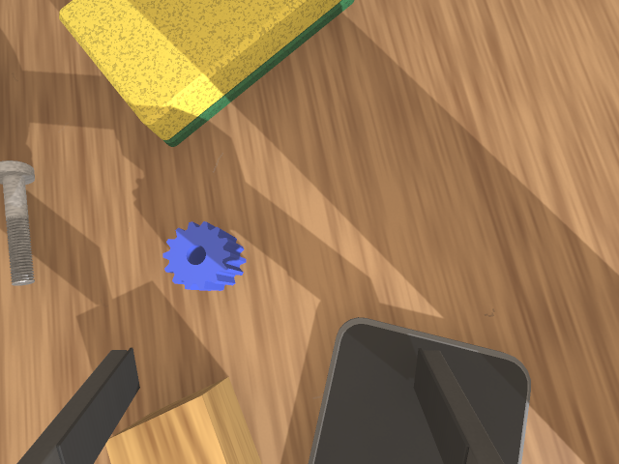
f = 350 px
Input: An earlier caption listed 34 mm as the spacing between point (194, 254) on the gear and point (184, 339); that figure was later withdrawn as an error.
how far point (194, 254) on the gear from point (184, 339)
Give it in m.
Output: 0.038 m
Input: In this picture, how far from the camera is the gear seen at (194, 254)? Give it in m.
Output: 0.136 m
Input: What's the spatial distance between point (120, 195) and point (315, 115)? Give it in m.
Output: 0.096 m
